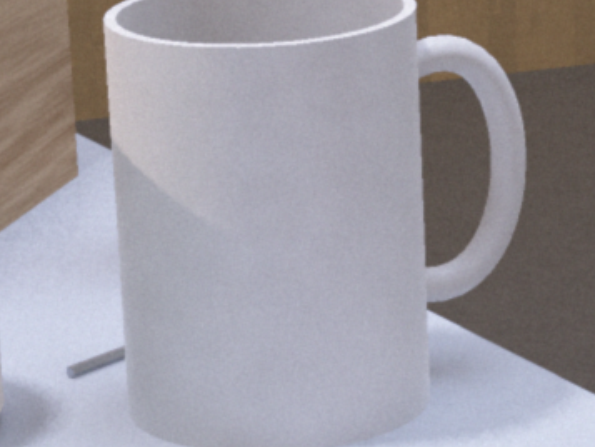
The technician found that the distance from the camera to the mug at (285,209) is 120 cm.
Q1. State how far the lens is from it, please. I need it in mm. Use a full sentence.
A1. The camera sees the mug at (285,209) at a depth of 1200 millimetres.

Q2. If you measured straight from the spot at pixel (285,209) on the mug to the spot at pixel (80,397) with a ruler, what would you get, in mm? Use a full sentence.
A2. A straight line from the spot at pixel (285,209) on the mug to the spot at pixel (80,397) would be 143 millimetres long.

